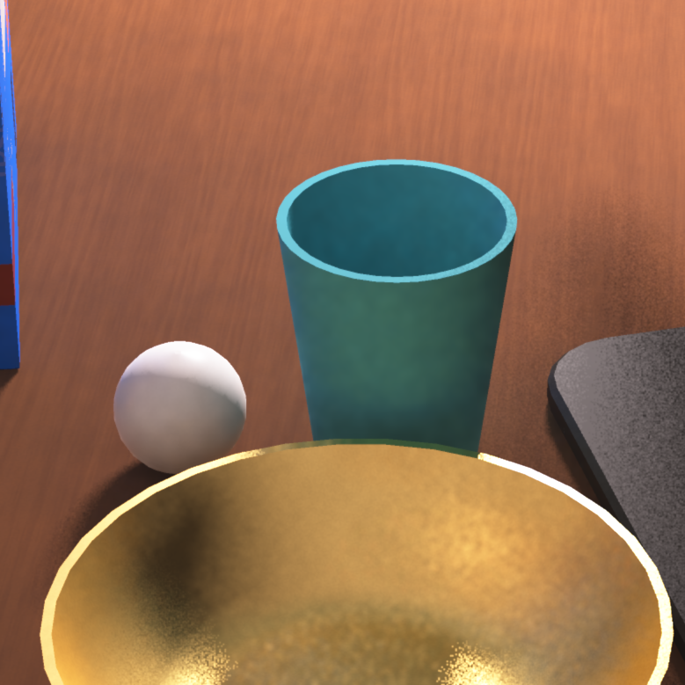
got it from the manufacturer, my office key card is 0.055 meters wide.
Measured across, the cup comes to 0.062 meters.
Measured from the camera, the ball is 0.963 meters away.
